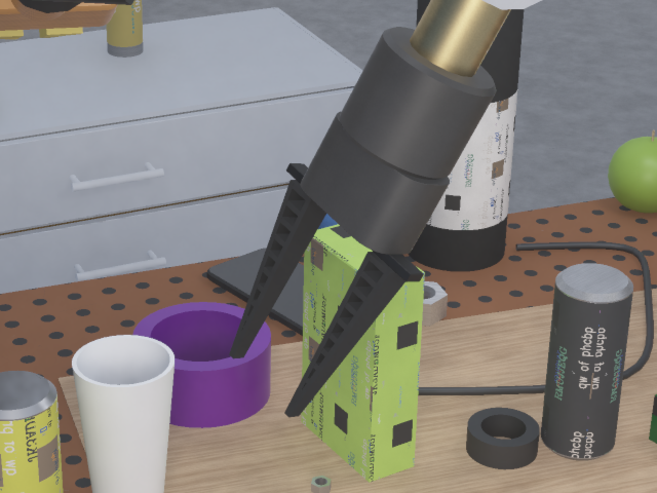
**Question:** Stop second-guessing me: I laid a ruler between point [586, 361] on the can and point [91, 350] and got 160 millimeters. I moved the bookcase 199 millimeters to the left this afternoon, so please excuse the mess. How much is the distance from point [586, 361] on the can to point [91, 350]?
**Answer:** 160 millimeters

